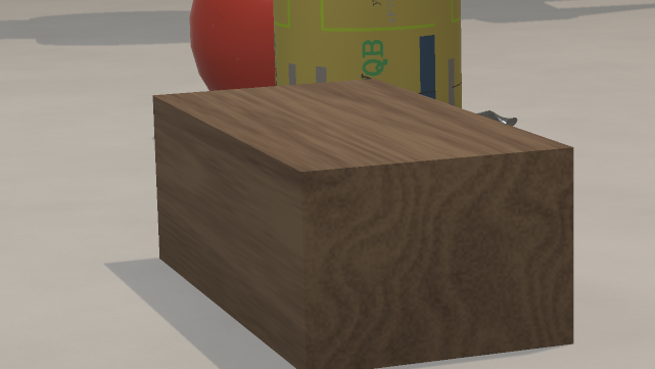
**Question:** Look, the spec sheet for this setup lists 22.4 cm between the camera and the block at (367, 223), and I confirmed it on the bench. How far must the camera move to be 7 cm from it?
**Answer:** 15.4 cm

